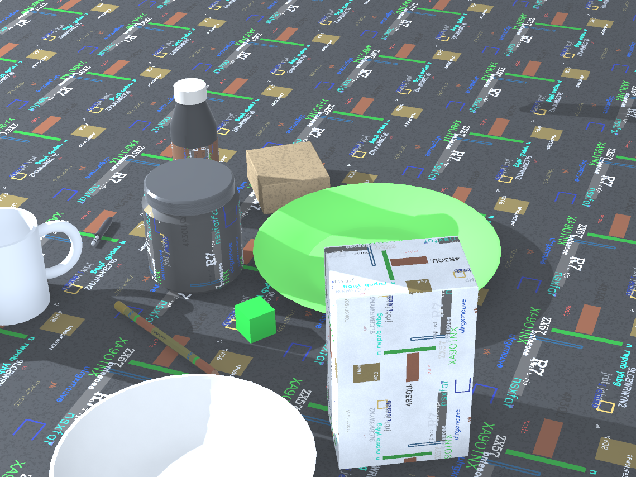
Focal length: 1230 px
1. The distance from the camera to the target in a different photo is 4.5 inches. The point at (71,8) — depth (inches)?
65.1 inches
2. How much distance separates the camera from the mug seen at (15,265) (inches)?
40.7 inches
